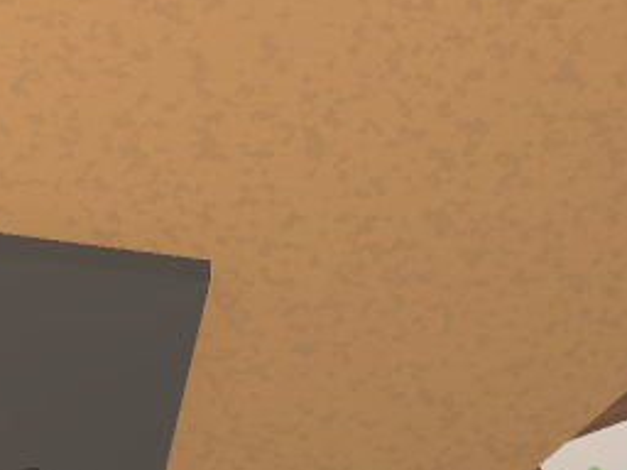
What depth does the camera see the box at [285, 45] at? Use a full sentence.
The box at [285, 45] sits 13.3 cm from the camera.

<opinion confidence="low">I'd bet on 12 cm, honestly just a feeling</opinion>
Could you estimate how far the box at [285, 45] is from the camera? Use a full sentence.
The distance from the camera to the box at [285, 45] is 13.3 cm.

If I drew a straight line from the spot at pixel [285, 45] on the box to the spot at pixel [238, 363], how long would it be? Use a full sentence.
As the crow flies, the spot at pixel [285, 45] on the box to the spot at pixel [238, 363] is 5.9 cm.

